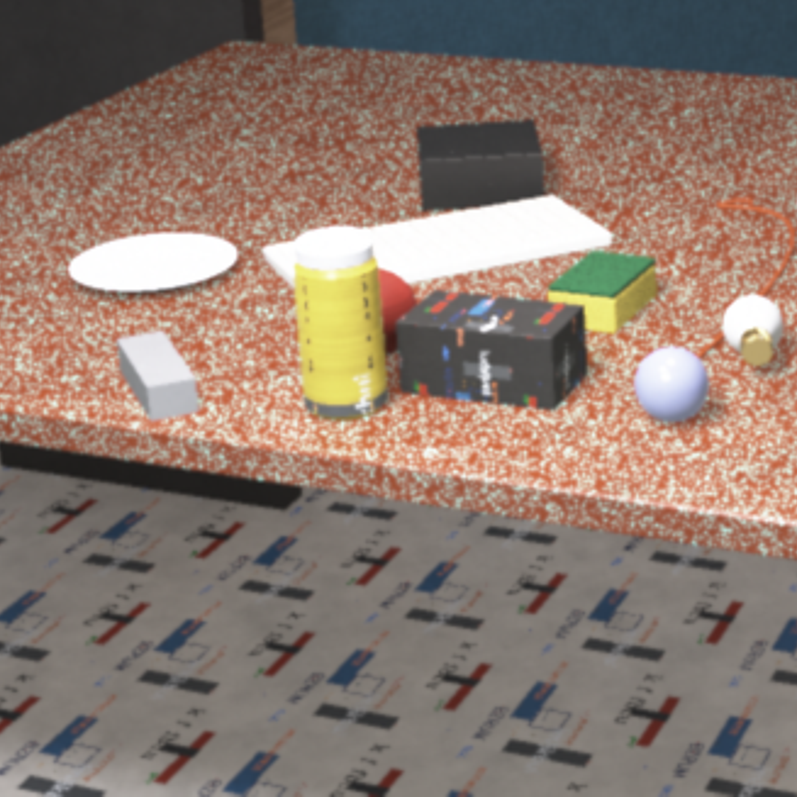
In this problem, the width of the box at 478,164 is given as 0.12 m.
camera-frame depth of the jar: 1.62 m.
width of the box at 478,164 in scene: 0.12 m.
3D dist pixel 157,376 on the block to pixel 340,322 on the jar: 0.16 m.
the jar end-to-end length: 0.14 m.
